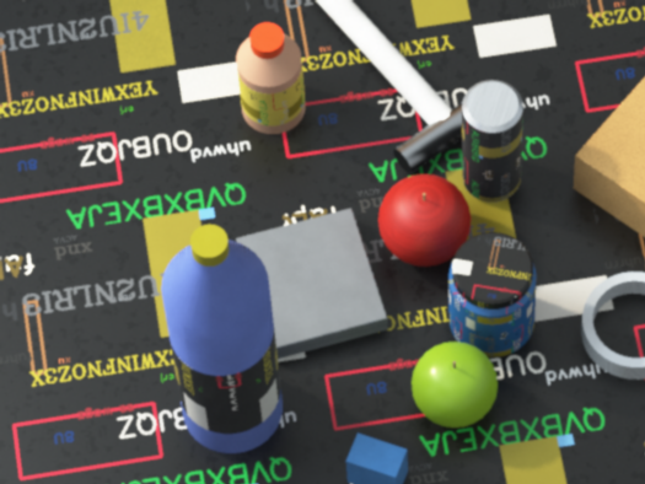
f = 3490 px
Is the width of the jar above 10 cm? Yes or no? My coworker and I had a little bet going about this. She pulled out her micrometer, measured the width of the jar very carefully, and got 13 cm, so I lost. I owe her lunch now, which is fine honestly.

Yes.

